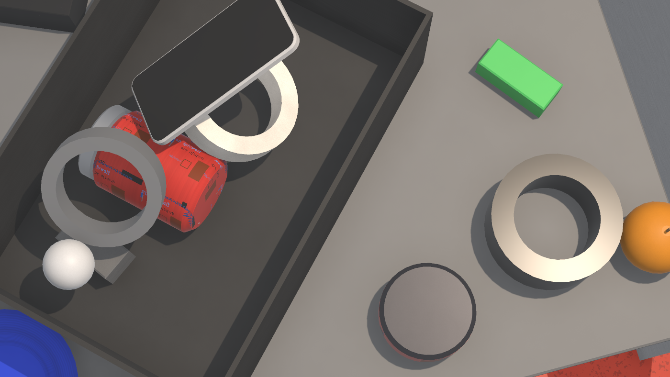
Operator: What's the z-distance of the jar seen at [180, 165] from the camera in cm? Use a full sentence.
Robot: Measured from the camera, the jar seen at [180, 165] is 88.1 cm away.
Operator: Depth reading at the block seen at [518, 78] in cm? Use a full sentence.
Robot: Seen from the camera, the block seen at [518, 78] lies at a depth of 95.1 cm.
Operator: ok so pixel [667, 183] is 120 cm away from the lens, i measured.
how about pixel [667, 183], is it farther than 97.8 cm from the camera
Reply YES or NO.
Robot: YES
